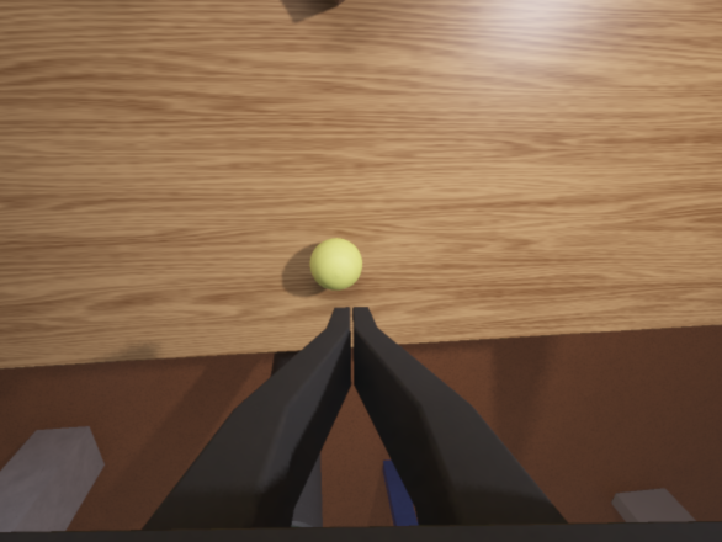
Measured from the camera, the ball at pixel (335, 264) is 25.2 centimeters away.
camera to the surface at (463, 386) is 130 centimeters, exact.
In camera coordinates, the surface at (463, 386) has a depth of 130 centimeters.
